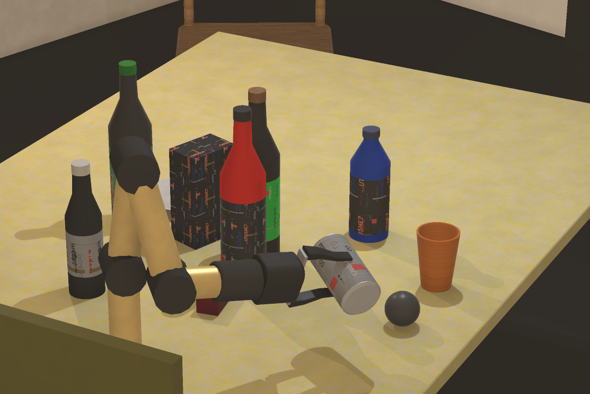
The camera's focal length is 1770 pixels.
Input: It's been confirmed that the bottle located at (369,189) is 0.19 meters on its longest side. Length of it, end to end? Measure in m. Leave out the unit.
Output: 0.19
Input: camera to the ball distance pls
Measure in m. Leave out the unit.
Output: 2.54
